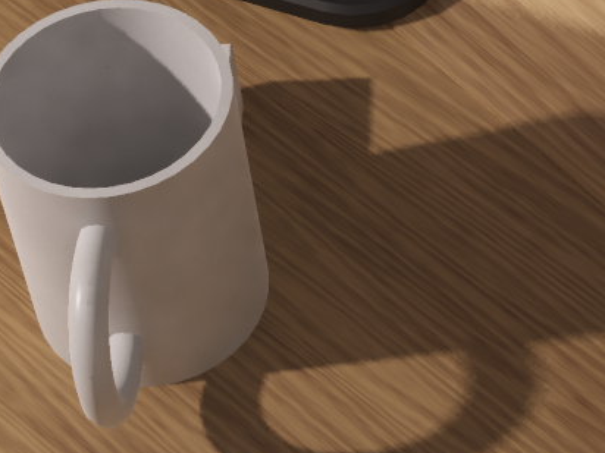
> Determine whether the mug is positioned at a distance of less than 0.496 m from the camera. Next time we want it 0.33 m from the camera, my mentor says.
nope
